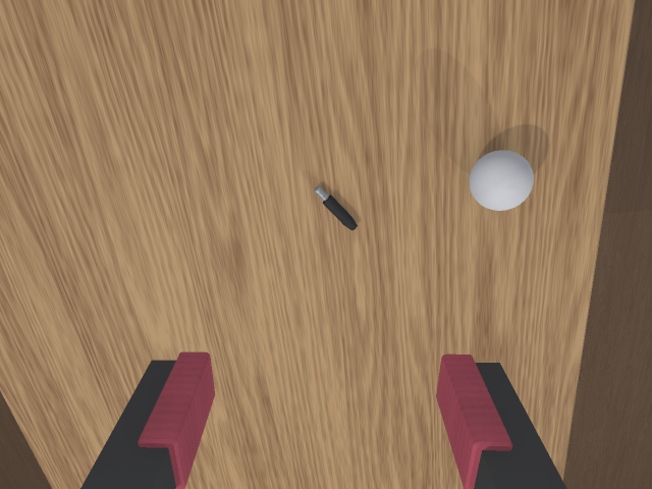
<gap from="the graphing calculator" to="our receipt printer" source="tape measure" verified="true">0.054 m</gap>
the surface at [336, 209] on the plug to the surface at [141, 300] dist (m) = 0.18
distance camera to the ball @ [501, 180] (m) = 0.277
